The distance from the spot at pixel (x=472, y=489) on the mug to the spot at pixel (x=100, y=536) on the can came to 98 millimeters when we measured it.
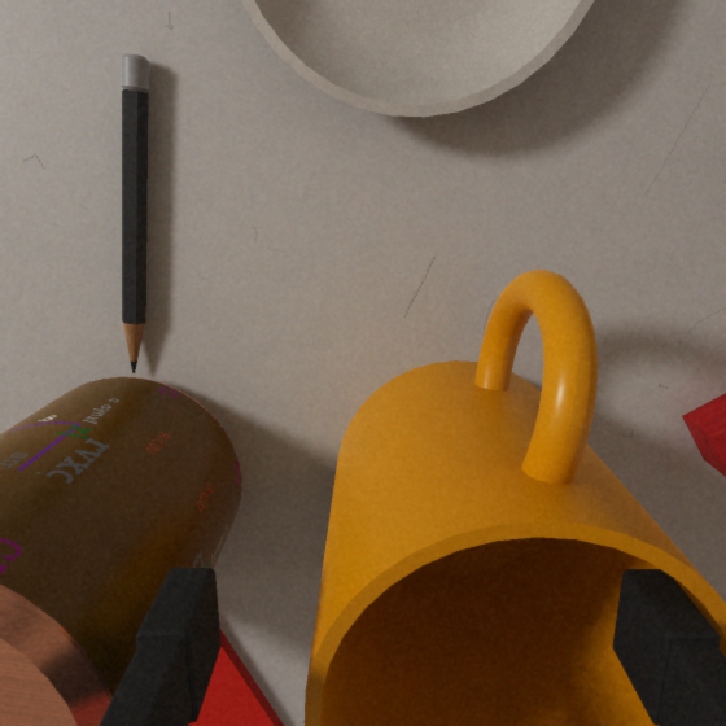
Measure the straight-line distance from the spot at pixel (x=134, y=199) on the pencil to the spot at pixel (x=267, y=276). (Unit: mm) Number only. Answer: 58
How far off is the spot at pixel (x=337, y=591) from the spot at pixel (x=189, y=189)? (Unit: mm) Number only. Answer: 166
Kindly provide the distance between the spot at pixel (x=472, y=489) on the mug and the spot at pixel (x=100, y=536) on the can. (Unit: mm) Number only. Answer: 98
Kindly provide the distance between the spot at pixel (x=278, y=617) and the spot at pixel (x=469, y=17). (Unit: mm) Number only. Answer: 270
